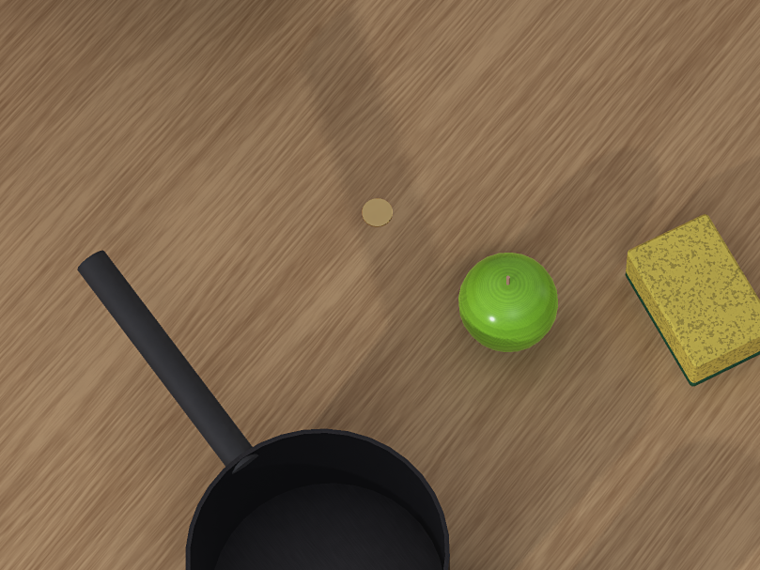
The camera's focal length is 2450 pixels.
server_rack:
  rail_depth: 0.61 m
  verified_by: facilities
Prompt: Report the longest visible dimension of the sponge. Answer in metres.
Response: 0.11 m

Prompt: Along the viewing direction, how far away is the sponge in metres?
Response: 1.7 m

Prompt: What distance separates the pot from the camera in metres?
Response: 1.67 m

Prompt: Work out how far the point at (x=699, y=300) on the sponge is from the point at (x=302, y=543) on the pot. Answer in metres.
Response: 0.32 m

